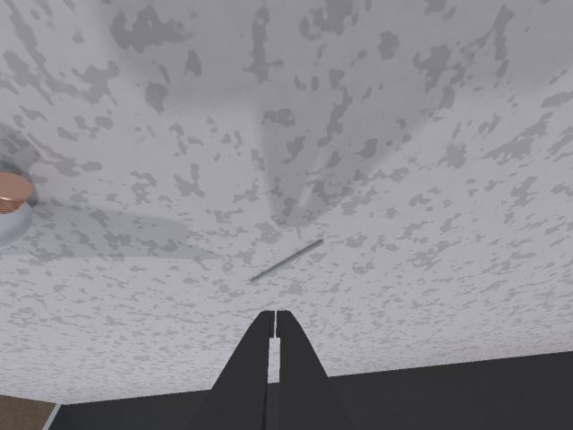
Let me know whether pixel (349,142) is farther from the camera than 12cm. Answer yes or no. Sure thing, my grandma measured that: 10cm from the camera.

no

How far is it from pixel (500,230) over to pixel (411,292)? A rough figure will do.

9cm

